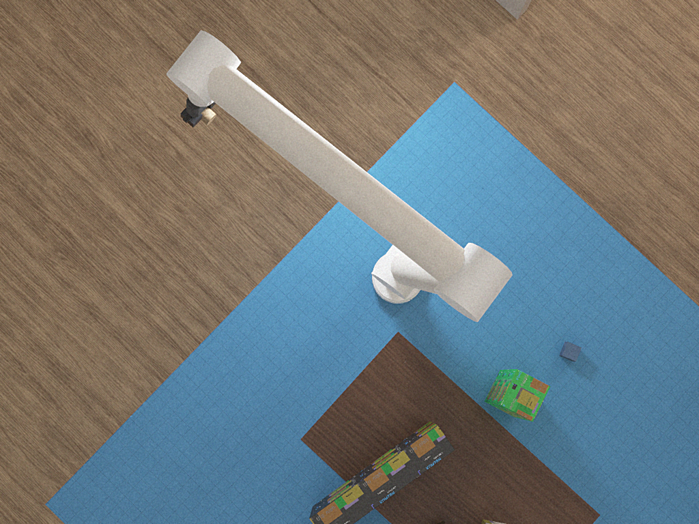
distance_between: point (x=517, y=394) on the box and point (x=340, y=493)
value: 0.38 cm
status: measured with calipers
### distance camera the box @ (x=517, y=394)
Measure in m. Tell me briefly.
Approximately 1.84 m.

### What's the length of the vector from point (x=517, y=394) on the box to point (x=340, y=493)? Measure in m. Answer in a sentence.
Roughly 0.38 m. The 0.38 cm figure must have the wrong number or unit.

